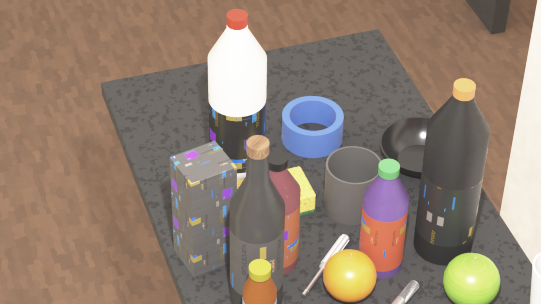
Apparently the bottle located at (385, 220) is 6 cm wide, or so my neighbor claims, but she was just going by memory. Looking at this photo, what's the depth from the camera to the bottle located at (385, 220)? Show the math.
Physical size ≈ 6.4 cm
Edges: (362, 216), (406, 220)
Size in pixels = sqrt((406 - 362)^2 + (220 - 216)^2) = 44 px
Focal length ≈ 1370 px
Distance = focal length * physical size / size in pixels = 1370 * 6.4 / 44 = 199.3 cm
